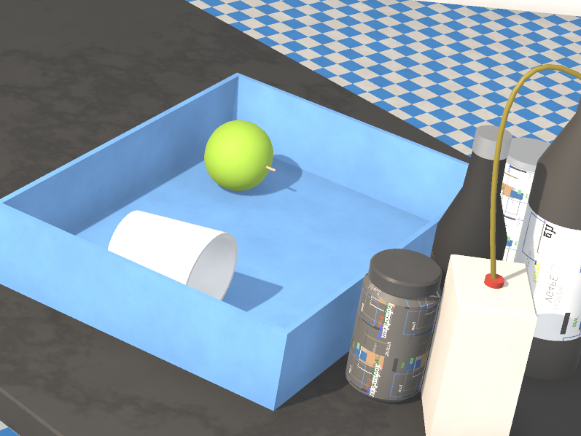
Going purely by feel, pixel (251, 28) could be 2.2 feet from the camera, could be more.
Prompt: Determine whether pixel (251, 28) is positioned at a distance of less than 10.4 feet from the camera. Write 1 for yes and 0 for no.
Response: 0

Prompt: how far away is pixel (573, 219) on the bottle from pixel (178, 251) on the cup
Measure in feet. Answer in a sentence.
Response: The vector from pixel (178, 251) on the cup to pixel (573, 219) on the bottle has a length of 1.1 feet.

